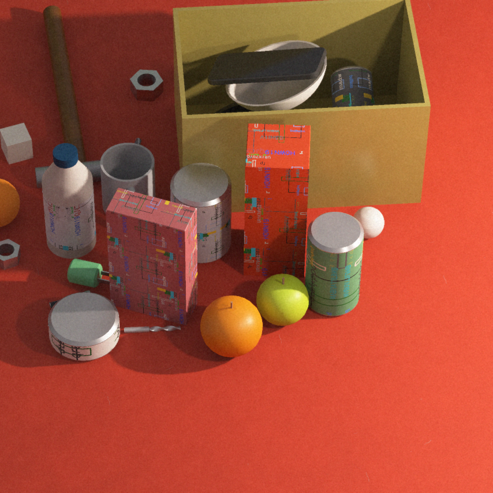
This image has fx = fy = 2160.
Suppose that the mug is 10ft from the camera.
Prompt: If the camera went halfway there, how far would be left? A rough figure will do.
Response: 5ft

